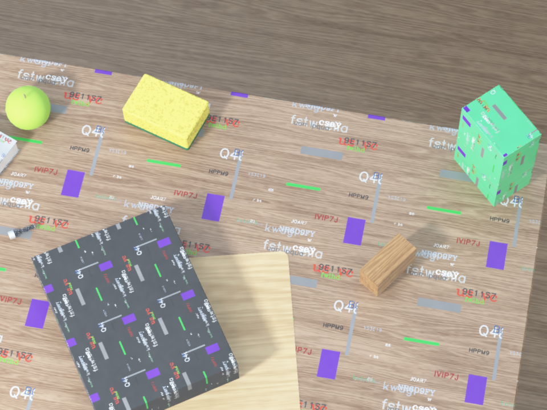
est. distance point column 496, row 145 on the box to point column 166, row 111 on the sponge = 0.49 m
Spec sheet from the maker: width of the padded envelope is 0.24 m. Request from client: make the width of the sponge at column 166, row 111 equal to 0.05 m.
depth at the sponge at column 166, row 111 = 2.64 m
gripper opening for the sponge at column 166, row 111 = 0.08 m
